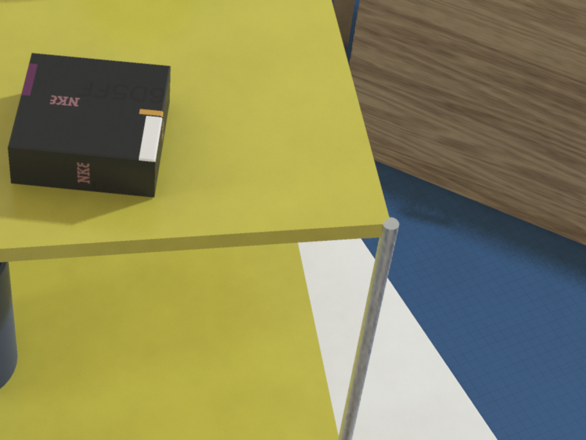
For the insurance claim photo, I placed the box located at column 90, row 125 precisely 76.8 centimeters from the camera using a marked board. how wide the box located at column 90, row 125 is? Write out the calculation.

Distance from the camera = 76.8 cm (as stated)
Edge pixels: (15, 117), (164, 132)
Size in the image = sqrt((164 - 15)^2 + (132 - 117)^2) = 150 px
Focal length: about 1460 px
True size = distance from the camera * size in the image / focal length = 76.8 * 150 / 1460 = 7.9 cm
